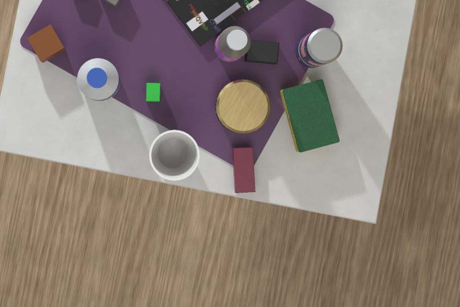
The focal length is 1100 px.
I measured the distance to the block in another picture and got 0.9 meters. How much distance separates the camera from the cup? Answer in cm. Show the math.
Real size ≈ 7.6 cm
Edges: (149, 155), (199, 155)
Size in the image = 199 − 149 = 50 px
Distance from the camera = focal length × real size ÷ size in the image = 1100 × 7.6 ÷ 50 = 167.2 cm
